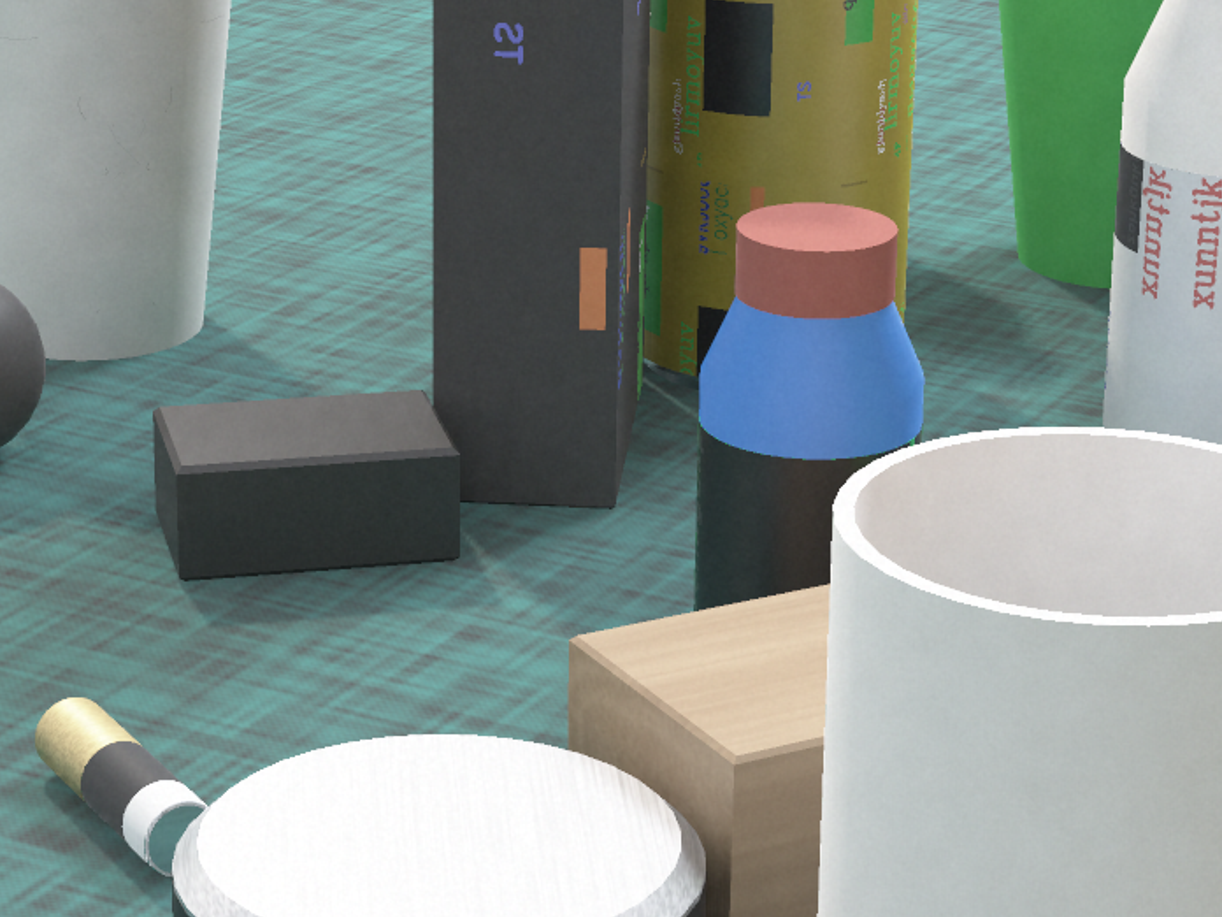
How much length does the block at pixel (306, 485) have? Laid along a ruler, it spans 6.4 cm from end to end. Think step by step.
Actual size ≈ 6.4 cm (your figure)
Answer: 6.4 cm
